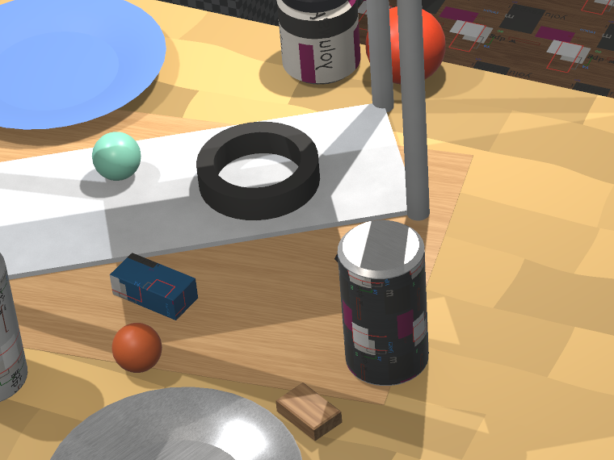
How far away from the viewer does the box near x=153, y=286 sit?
Approx. 1.77 m.
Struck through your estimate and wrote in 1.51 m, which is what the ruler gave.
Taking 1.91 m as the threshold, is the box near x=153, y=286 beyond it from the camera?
No.
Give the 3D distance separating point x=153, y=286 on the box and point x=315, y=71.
Approx. 0.27 m.
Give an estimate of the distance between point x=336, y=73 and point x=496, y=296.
Approx. 0.27 m.
